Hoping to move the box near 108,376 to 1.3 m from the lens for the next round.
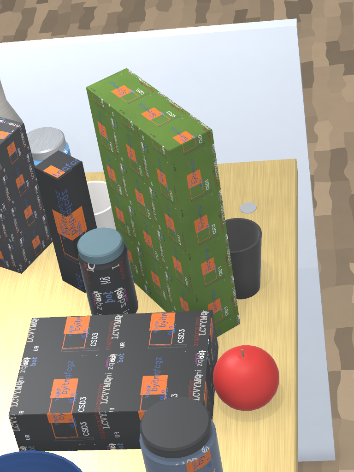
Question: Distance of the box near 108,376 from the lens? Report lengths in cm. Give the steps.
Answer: Physical size ≈ 22.5 cm
Opposite edges: (15, 386), (212, 377)
Apparent size = √((212 - 15)² + (386 - 377)²) = 197 px
Focal length ≈ 1320 px
Depth = focal length · physical size / apparent size = 1320 · 22.5 / 197 = 150.8 cm
